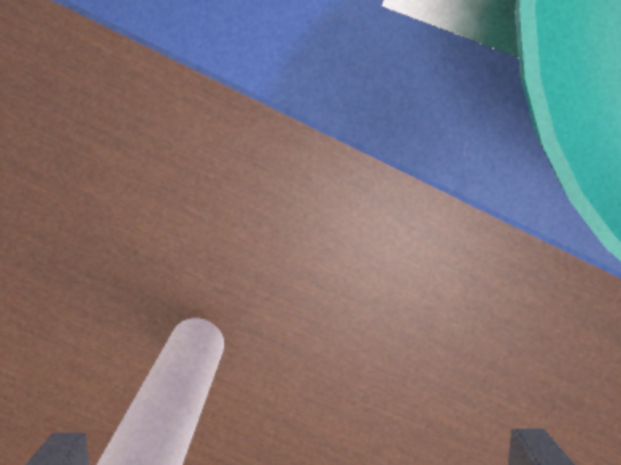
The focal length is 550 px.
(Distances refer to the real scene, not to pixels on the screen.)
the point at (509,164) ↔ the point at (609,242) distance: 0.054 meters
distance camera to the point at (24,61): 0.803 meters
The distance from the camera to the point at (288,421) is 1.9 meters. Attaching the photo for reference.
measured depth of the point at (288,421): 1.9 meters
